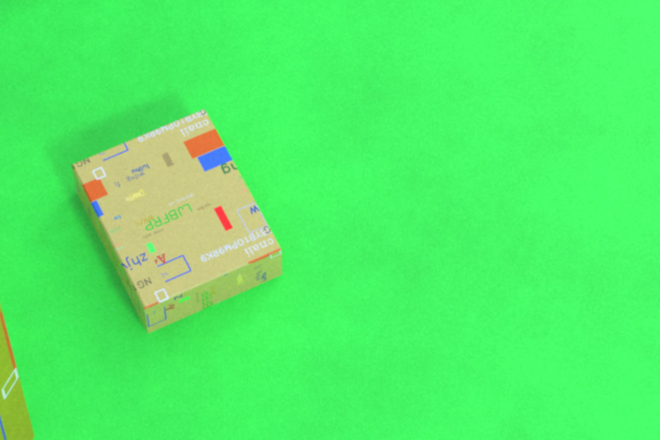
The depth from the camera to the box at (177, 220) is 111 centimetres.
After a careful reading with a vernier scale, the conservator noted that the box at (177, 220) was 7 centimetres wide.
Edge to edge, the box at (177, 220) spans 7 centimetres.
